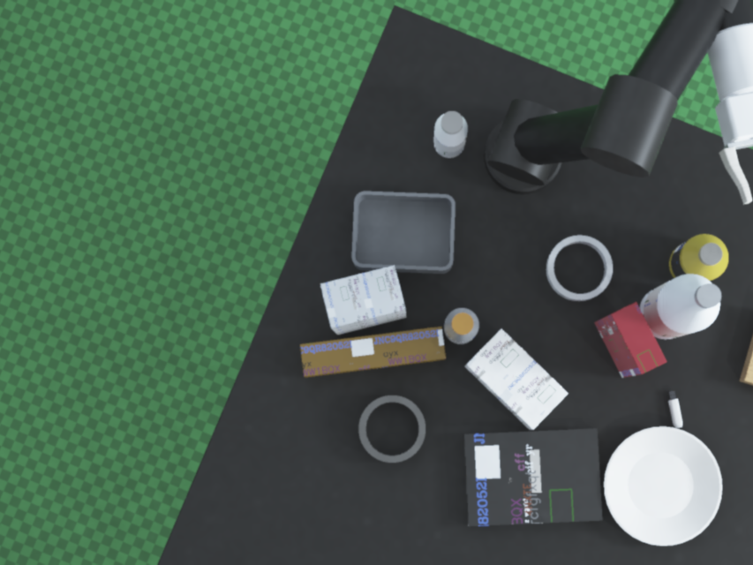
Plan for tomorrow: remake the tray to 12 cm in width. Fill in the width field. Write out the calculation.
Distance from the camera: about 202.3 cm
Edge pixels: (353, 230), (454, 234)
Apparent size = sqrt((454 - 353)^2 + (234 - 230)^2) = 101 px
Focal length: about 1400 px
Actual size = distance from the camera * apparent size / focal length = 202.3 * 101 / 1400 = 14.6 cm
